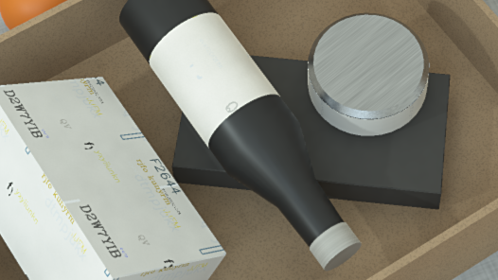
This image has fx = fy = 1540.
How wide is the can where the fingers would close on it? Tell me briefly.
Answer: 8.4 centimeters
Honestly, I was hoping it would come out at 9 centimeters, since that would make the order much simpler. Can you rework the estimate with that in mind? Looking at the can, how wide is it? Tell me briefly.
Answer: roughly 8.4 centimeters
